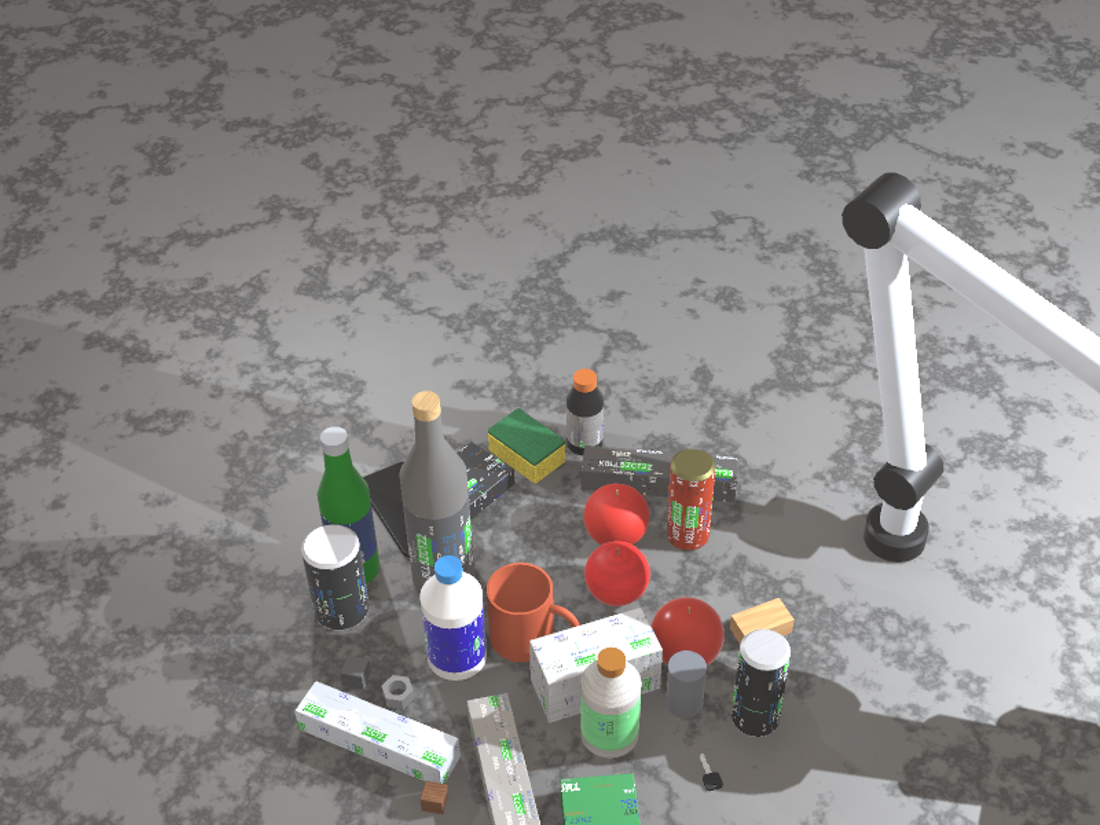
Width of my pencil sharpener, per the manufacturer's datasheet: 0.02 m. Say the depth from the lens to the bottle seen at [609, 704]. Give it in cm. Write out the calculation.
True span ≈ 6.3 cm
Edge pixels: (580, 702), (640, 702)
Span in the image = 640 - 580 = 60 px
Focal length ≈ 1510 px
Depth = focal length * true span / span in the image = 1510 * 6.3 / 60 = 158.6 cm
